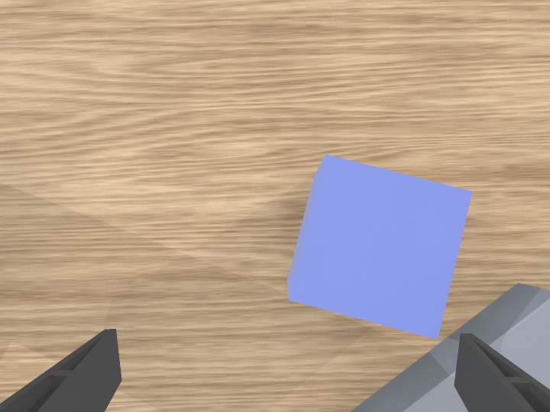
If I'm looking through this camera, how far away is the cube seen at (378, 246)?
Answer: 14.5 cm
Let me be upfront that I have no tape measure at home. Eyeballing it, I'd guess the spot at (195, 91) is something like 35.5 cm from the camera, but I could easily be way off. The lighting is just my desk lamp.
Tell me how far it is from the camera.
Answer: 20.6 cm
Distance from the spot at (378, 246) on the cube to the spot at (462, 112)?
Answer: 10.2 cm
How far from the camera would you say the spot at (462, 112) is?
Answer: 20.3 cm
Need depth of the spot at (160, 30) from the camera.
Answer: 20.9 cm
